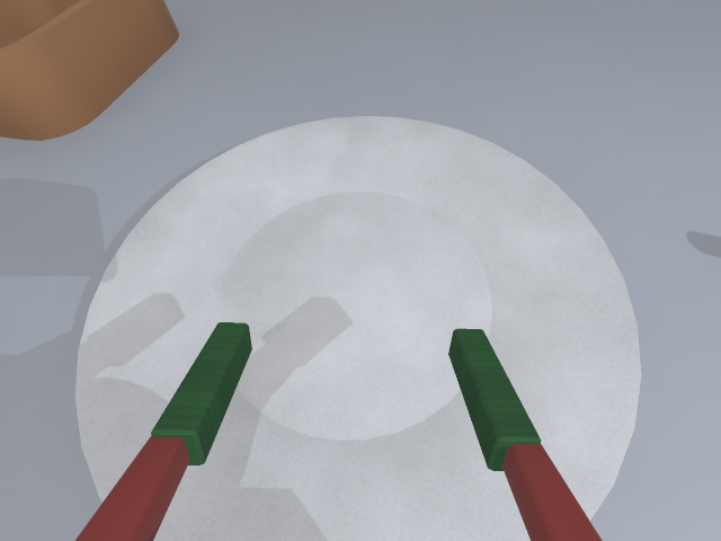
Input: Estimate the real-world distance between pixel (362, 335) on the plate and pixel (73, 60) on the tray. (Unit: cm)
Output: About 22.8 centimetres.
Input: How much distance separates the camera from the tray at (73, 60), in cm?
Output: Maybe 19.2 centimetres.
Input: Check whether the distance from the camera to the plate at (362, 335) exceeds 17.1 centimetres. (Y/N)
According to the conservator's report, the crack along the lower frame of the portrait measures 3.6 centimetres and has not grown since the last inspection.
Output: N
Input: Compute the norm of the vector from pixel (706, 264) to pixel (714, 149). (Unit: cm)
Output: I'd say 7.4 centimetres.
